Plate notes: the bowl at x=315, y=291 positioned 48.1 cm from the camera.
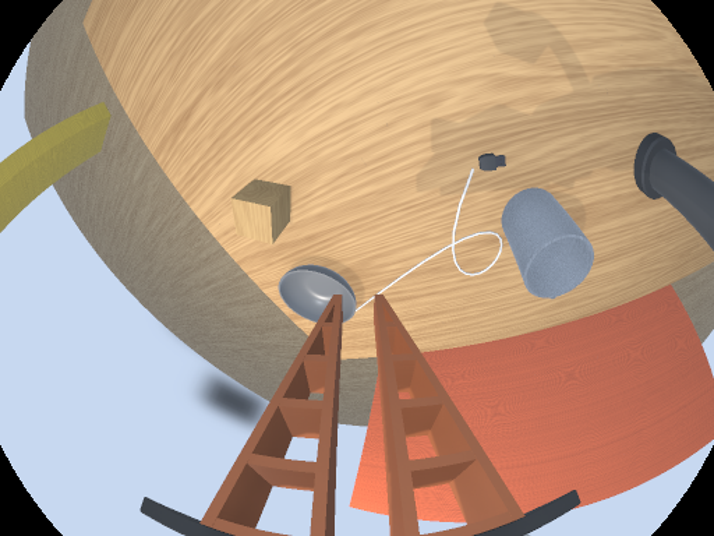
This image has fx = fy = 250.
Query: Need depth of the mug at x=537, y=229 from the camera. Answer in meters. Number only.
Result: 0.212
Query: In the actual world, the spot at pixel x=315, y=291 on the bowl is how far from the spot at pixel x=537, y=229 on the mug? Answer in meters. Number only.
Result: 0.392
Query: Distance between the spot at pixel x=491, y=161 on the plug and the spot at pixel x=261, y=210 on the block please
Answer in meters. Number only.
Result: 0.293
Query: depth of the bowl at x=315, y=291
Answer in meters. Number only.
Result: 0.481
